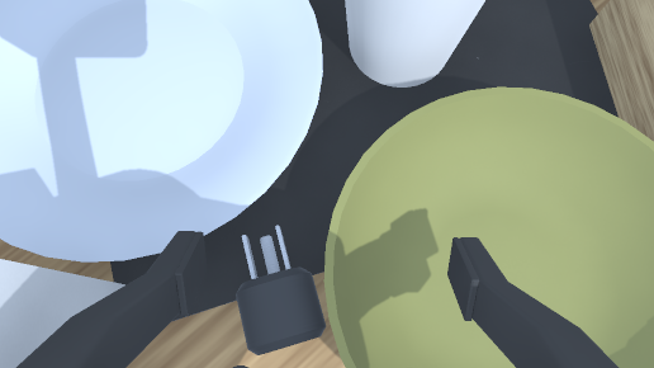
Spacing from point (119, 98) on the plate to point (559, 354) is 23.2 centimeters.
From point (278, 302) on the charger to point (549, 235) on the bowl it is 13.6 centimeters.
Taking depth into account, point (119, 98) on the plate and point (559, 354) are 23.2 centimeters apart.
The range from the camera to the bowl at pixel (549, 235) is 22.1 centimeters.
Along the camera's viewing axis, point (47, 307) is 15.6 centimeters out.
